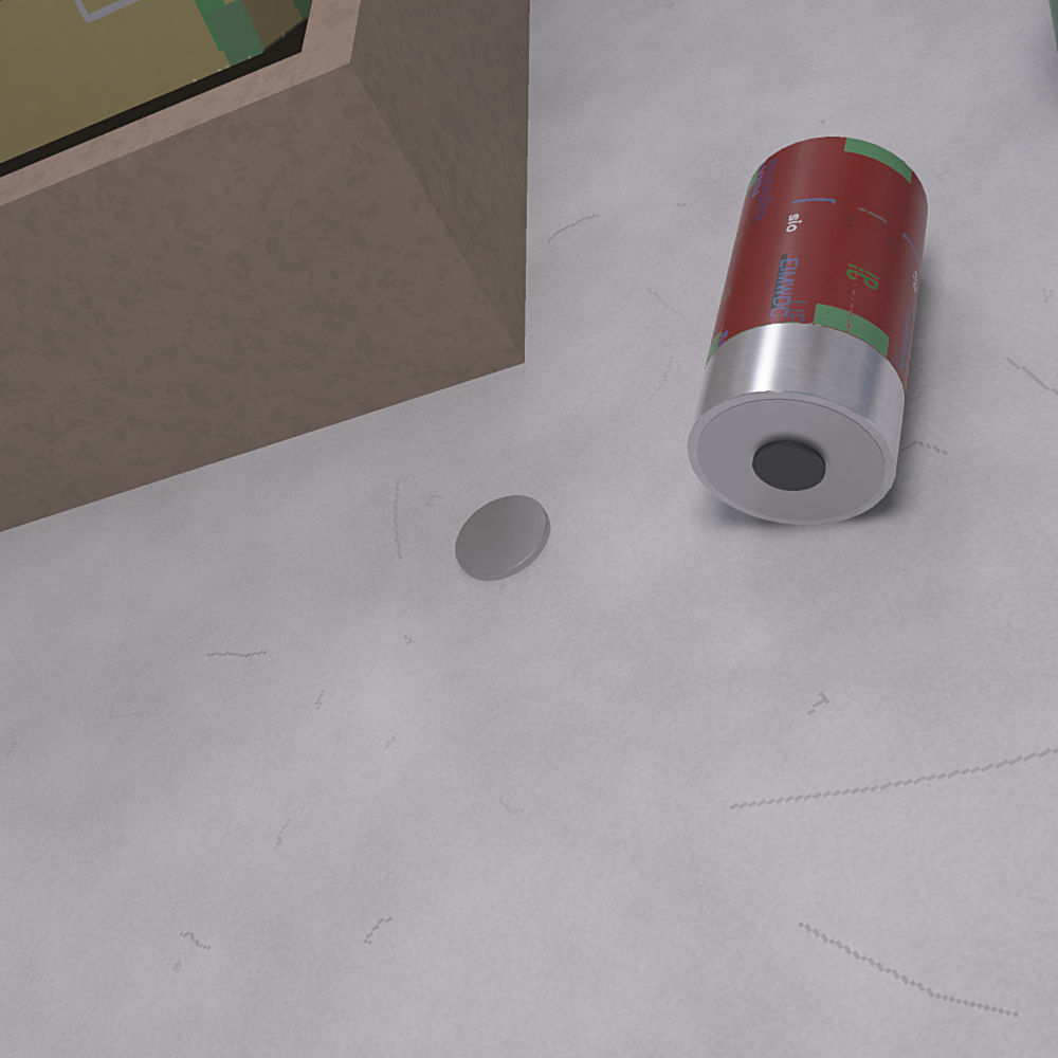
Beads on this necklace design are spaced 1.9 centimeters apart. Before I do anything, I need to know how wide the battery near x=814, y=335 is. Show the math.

Depth ≈ 23.4 cm
Opposite edges: (716, 317), (911, 342)
Size in the image = sqrt((911 - 716)^2 + (342 - 317)^2) = 197 px
Focal length ≈ 1430 px
True size = depth * size in the image / focal length = 23.4 * 197 / 1430 = 3.2 cm
